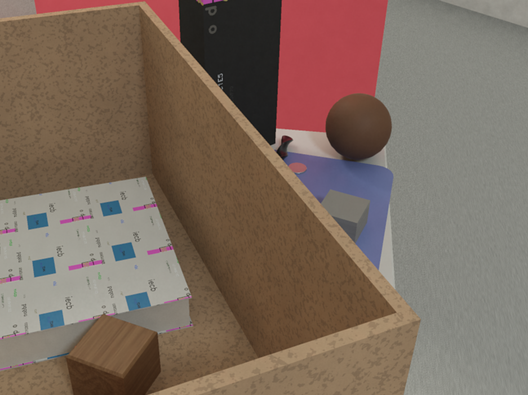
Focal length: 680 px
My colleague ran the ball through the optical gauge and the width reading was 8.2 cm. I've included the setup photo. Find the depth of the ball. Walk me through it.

Actual size ≈ 8.2 cm, as given
Endpoints: (325, 126), (391, 126)
Size in pixels = 391 − 325 = 66 px
Distance = focal length × actual size ÷ size in pixels = 680 × 8.2 ÷ 66 = 84.5 cm
